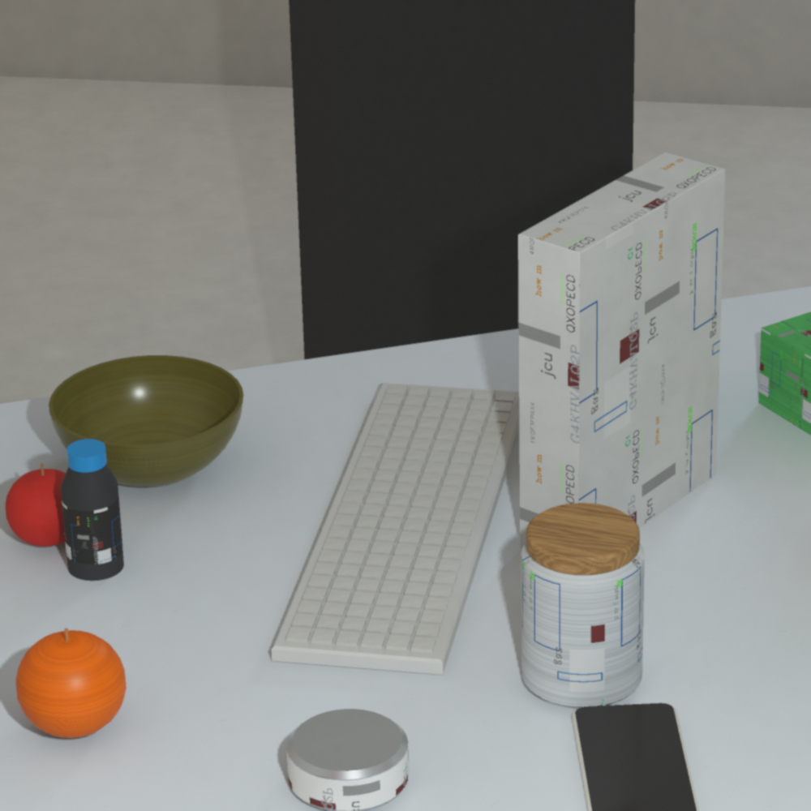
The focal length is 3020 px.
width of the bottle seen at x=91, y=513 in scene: 0.04 m
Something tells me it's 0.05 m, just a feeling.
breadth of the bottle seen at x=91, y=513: 0.04 m
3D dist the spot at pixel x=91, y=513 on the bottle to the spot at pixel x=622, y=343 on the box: 0.43 m
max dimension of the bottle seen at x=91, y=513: 0.11 m
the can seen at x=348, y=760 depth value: 2.09 m
